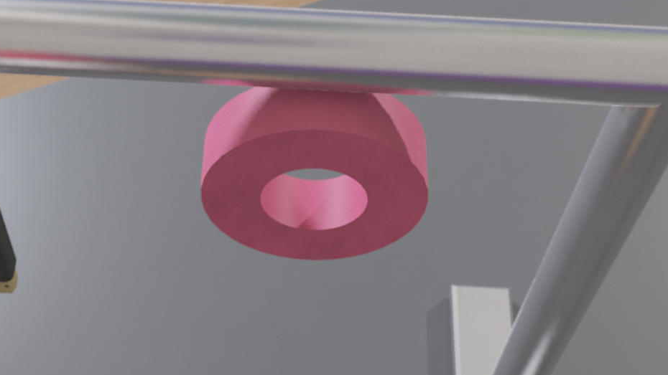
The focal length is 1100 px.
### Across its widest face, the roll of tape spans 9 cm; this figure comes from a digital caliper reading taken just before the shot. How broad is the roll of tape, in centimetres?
9 cm

